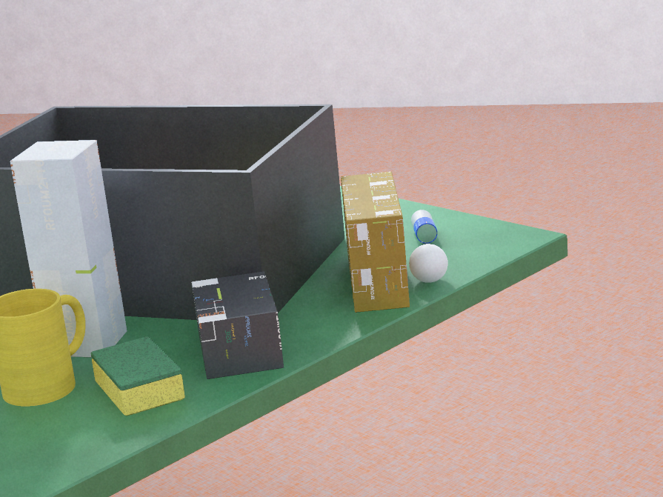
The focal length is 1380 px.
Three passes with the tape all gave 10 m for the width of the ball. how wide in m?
That 10 m doesn't fit this picture. I'd estimate 0.04 m.
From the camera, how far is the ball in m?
About 1.51 m
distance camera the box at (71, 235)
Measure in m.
About 1.39 m
